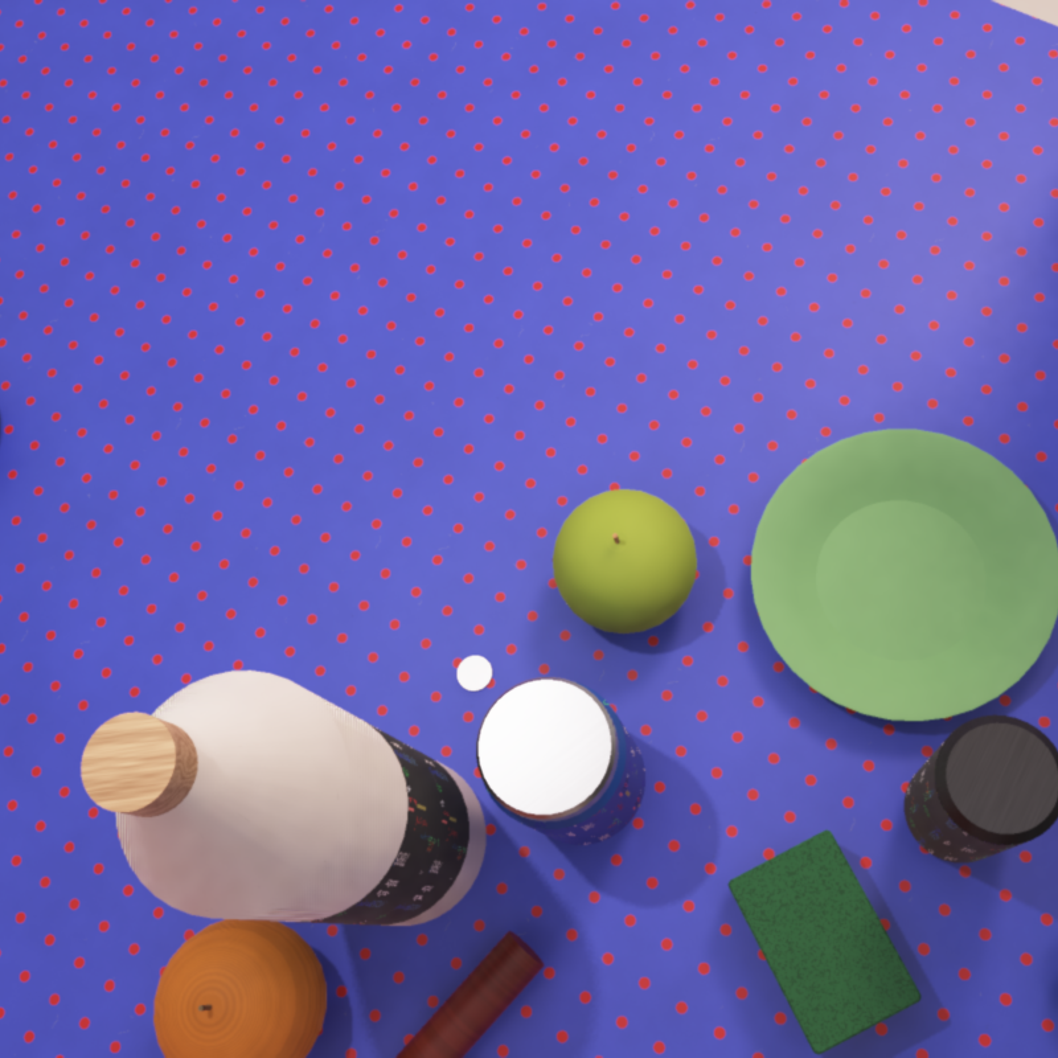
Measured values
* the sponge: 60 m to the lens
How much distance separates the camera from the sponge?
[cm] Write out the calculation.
60 m can't be right, so I'll go by the picture.
Real size ≈ 5.5 cm
Edges: (772, 968), (874, 914)
Size in pixels = √((874 − 772)² + (968 − 914)²) = 115 px
Focal length ≈ 1270 px
Distance = focal length × real size / size in pixels = 1270 × 5.5 / 115 = 60.7 cm
